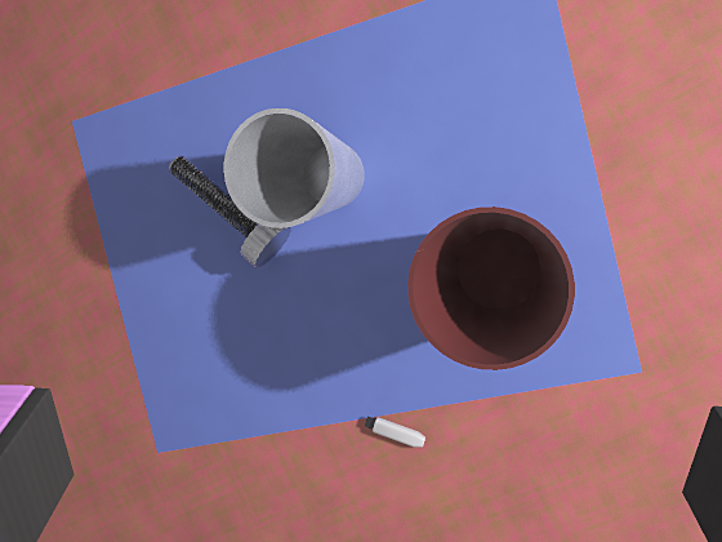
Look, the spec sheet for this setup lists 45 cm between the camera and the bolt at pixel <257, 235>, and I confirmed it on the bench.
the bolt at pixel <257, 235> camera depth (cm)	45
